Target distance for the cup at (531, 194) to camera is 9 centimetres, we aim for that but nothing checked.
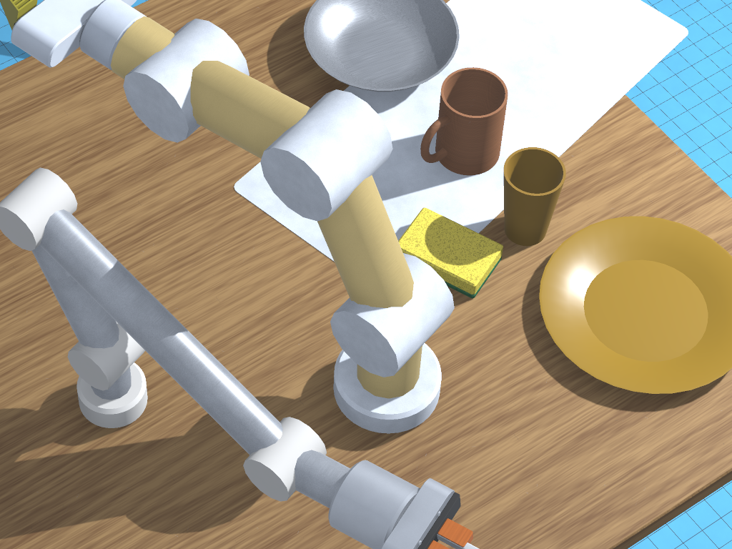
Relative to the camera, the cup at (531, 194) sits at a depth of 218 centimetres.
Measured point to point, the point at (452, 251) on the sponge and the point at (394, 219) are 9 centimetres apart.
